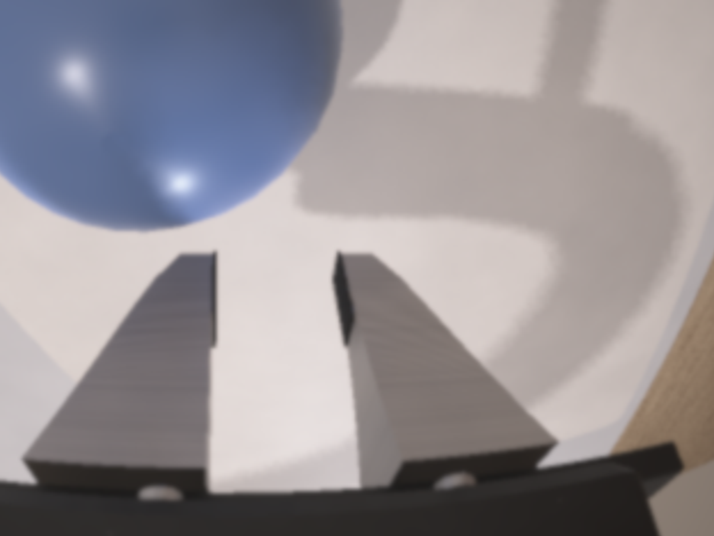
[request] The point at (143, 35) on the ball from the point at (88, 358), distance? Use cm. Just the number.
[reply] 17.4
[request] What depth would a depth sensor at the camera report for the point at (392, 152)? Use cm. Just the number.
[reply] 15.5
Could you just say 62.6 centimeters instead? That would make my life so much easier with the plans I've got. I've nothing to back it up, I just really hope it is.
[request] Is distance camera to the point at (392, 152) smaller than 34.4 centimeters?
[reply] Yep
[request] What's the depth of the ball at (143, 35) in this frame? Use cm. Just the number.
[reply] 5.6
